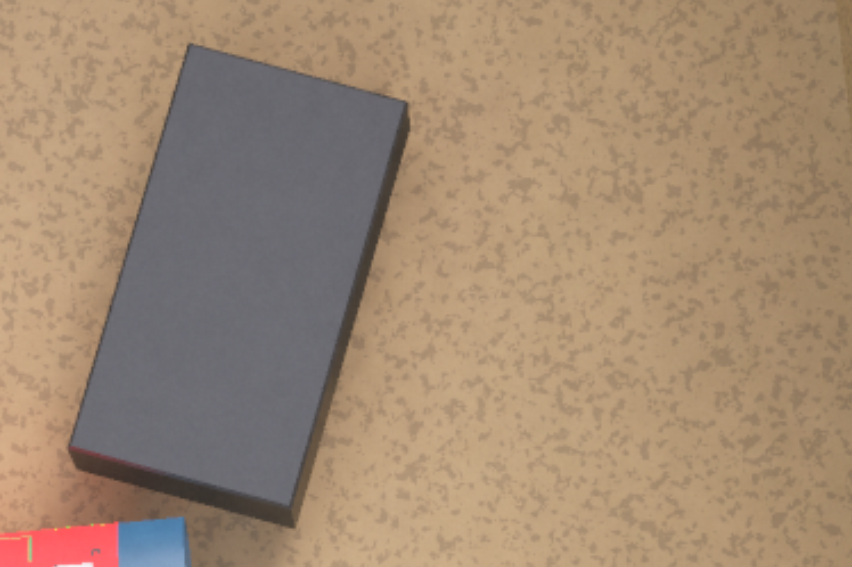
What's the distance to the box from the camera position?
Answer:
114.6 cm.
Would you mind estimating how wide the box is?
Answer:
5.5 cm.
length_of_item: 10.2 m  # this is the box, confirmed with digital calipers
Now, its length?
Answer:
10.2 m can't be right. It looks like about 10.2 cm.
